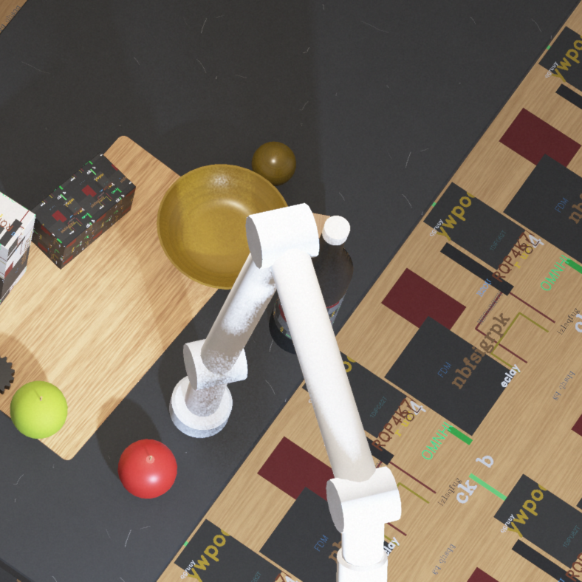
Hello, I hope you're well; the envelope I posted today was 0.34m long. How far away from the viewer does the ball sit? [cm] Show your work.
Physical span ≈ 5.6 cm
Opposite edges: (256, 149), (293, 174)
Span in the image = √((293 - 256)² + (174 - 149)²) = 45 px
Focal length ≈ 3170 px
Depth = focal length · physical span / span in the image = 3170 · 5.6 / 45 = 394.5 cm
